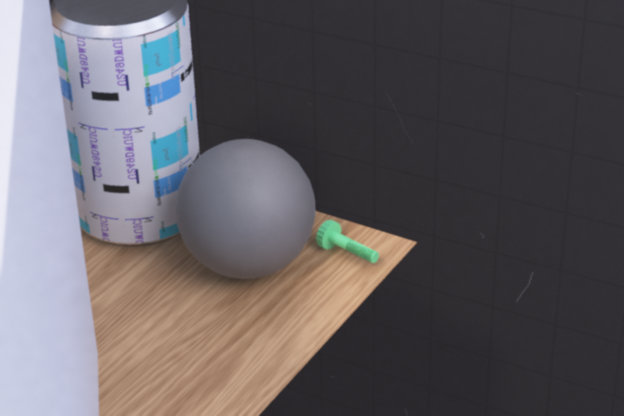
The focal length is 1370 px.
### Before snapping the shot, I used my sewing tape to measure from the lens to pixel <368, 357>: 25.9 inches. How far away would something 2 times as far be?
51.8 inches

